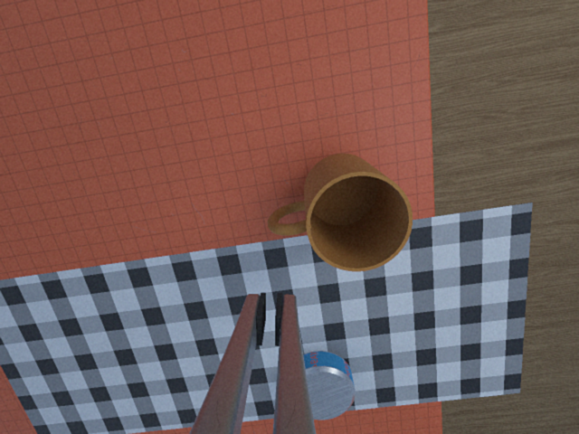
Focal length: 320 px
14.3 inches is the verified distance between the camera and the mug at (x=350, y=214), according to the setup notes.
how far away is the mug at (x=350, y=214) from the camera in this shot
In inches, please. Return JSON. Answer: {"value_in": 14.3}
